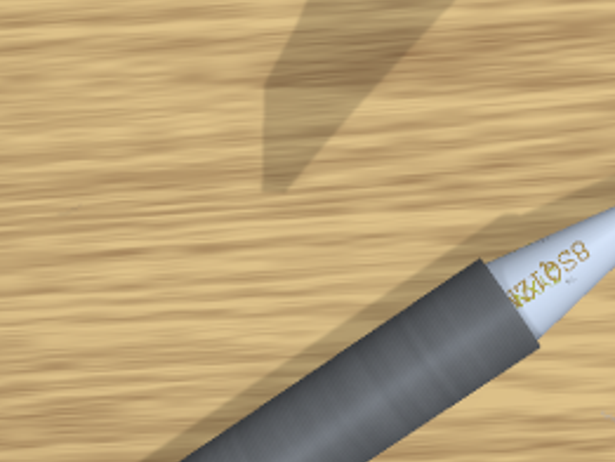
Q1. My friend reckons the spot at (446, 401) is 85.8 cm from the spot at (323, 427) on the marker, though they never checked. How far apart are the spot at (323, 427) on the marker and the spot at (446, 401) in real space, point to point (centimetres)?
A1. 2.1

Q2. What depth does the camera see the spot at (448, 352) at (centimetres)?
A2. 17

